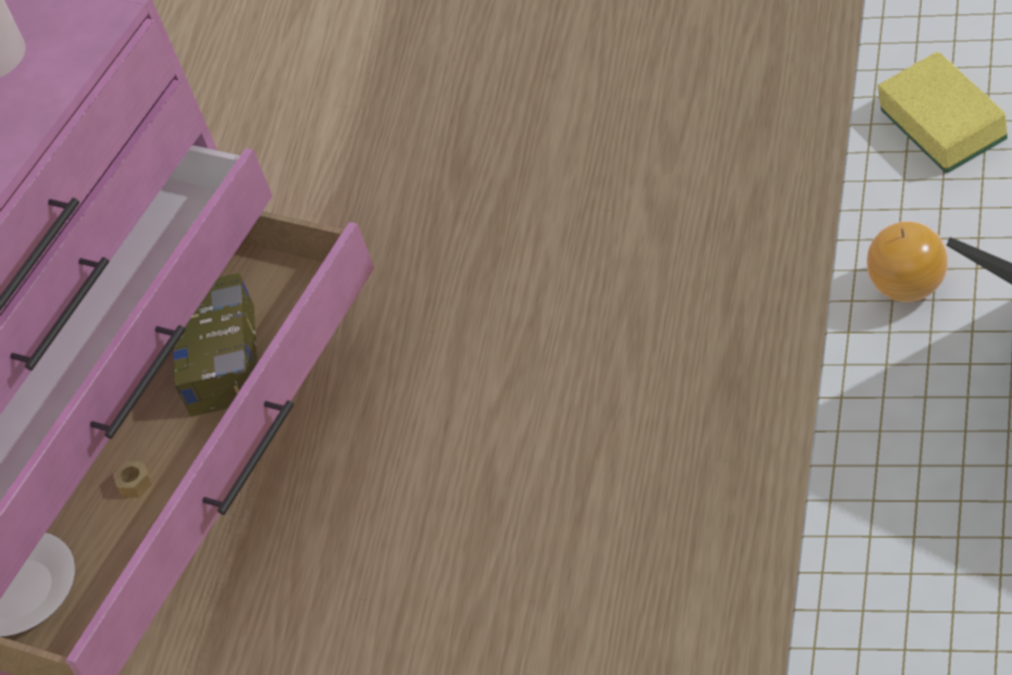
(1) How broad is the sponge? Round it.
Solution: Around 8 cm, I'd say.
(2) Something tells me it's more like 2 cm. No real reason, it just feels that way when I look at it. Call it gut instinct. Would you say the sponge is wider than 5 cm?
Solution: yep
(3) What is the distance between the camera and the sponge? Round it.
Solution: That's 227 cm.
